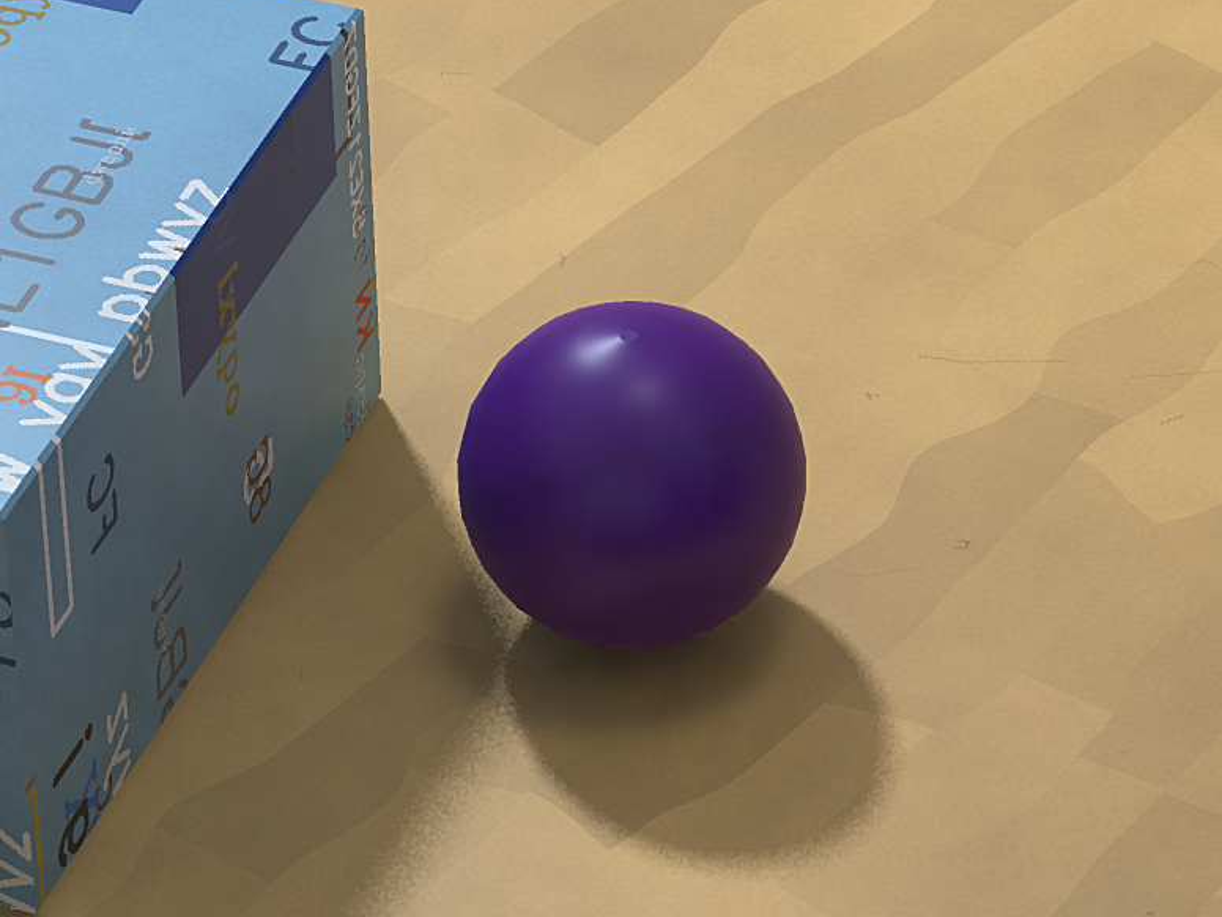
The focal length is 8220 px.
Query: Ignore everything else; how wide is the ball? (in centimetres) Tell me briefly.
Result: That'd be about 4.8cm.
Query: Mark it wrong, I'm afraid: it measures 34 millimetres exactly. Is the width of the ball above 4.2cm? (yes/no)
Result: No
